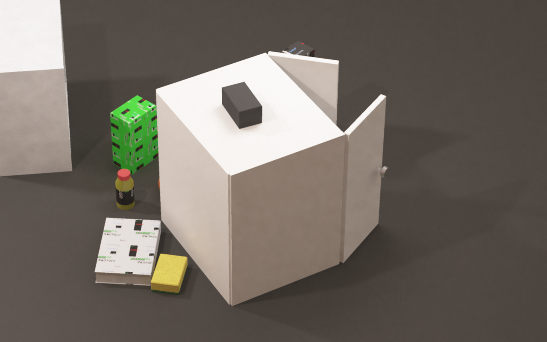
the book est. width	0.14 m
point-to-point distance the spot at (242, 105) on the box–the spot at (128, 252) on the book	0.49 m
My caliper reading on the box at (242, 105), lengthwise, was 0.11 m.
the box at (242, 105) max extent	0.11 m
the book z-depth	4.06 m
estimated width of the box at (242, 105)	0.07 m
